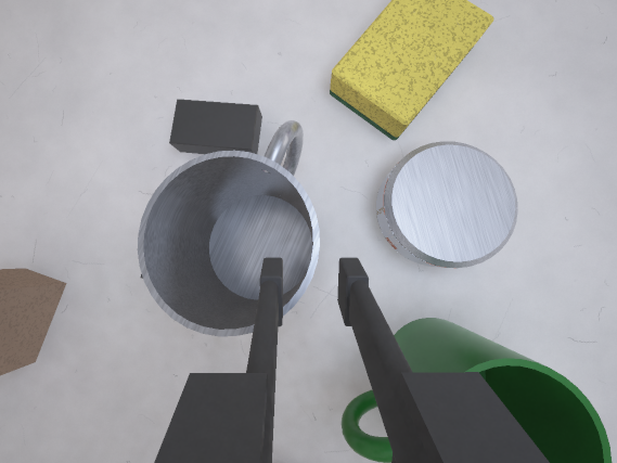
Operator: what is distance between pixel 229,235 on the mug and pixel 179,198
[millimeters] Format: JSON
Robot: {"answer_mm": 77}
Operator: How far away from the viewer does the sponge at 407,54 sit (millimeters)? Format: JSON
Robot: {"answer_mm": 218}
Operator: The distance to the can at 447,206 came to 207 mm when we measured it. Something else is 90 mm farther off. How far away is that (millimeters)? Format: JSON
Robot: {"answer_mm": 297}
